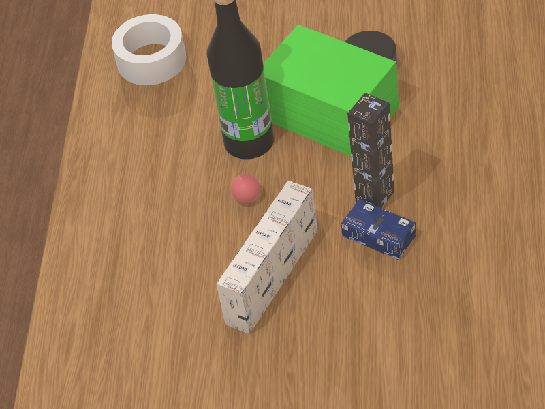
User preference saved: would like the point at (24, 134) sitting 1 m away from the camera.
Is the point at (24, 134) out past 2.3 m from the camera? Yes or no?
Yes
